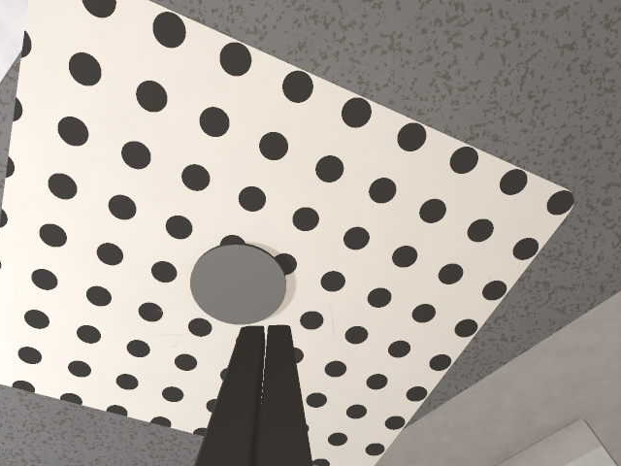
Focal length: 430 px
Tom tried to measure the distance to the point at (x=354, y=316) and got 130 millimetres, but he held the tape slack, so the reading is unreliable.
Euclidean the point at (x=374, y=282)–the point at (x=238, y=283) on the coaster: 123 millimetres
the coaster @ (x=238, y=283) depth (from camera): 388 millimetres
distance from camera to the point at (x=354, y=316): 415 millimetres
